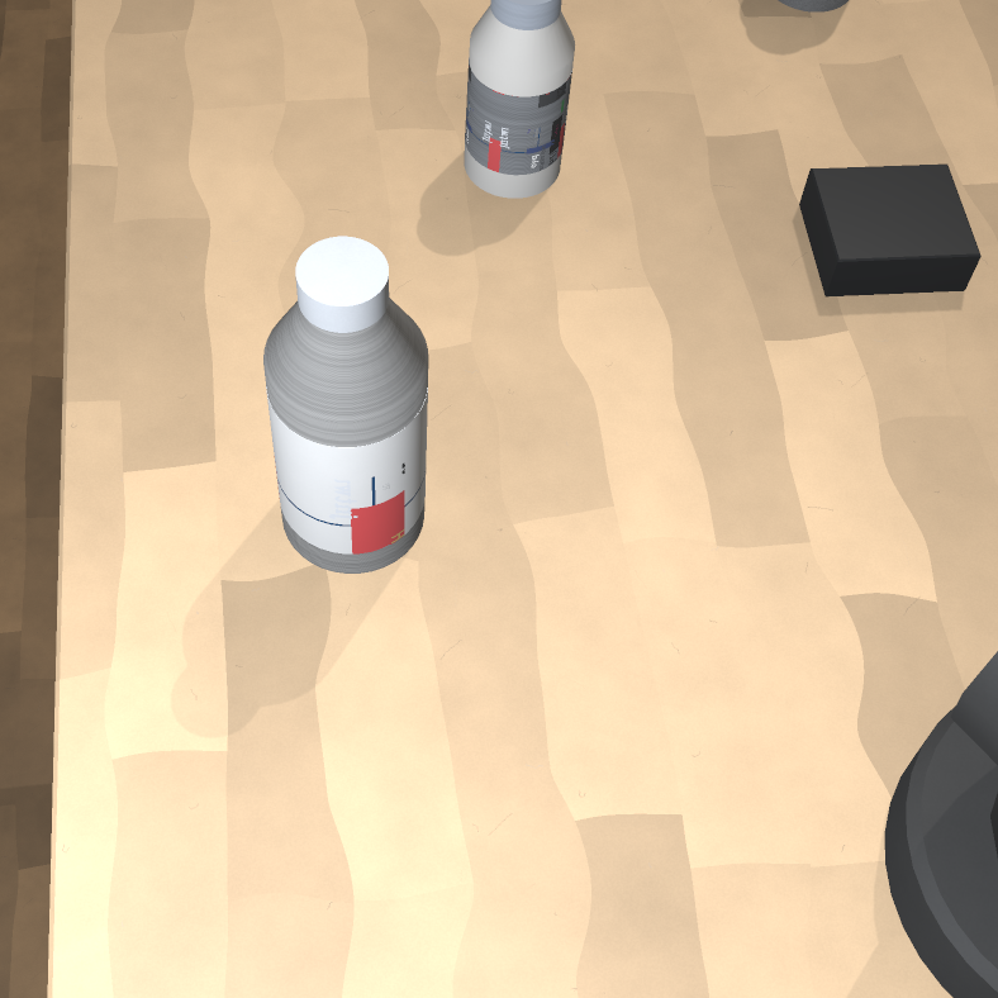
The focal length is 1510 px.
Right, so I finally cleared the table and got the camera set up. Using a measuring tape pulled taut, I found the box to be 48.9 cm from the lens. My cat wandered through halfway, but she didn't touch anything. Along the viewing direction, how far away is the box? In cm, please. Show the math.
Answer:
Depth = 48.9 cm (as stated)
No estimate is needed, so the answer is 48.9 cm.
